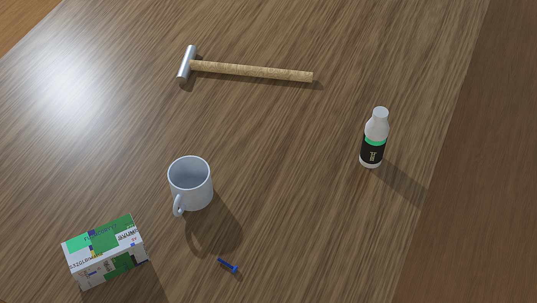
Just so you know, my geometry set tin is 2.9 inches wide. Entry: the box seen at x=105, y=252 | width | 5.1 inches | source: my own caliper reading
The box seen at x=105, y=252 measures 5.1 inches across.
